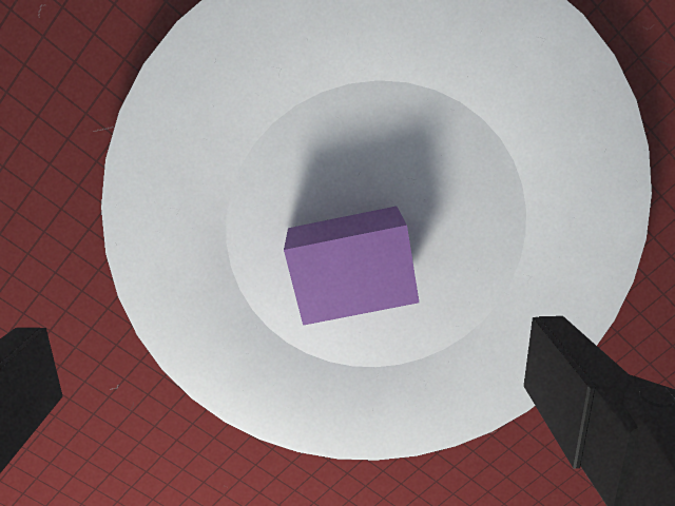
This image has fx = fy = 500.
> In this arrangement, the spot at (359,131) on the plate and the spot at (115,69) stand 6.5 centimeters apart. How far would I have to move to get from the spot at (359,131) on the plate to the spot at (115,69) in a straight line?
6.5 centimeters
